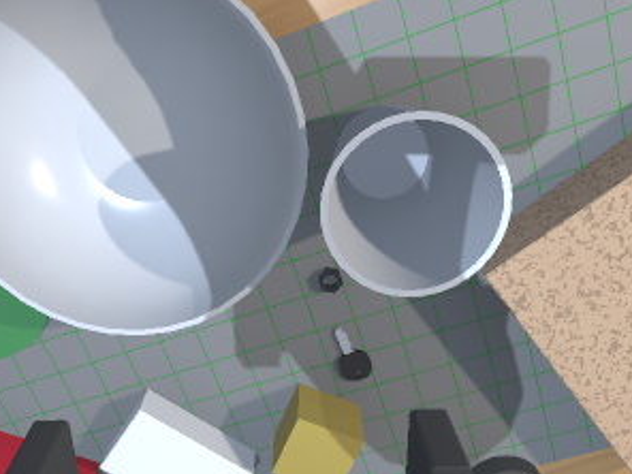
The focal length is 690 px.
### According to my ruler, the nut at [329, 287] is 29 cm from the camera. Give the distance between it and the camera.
That's given as 29 cm.

